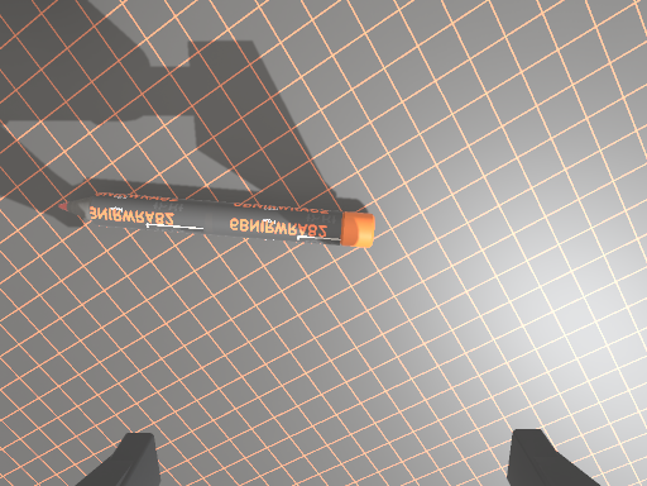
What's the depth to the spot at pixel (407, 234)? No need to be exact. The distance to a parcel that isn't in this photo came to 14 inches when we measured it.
7 inches.

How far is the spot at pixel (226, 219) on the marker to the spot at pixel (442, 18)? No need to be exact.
4 inches.

